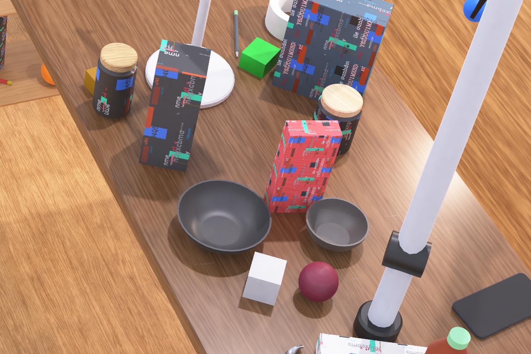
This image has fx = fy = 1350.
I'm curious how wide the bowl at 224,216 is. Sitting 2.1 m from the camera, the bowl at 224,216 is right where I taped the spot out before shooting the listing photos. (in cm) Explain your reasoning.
Depth ≈ 210.0 cm (as stated)
Edges: (178, 217), (271, 217)
Span in pixels = 271 - 178 = 93 px
Real span = depth × span in pixels / focal length = 210.0 × 93 / 1350 = 14.5 cm
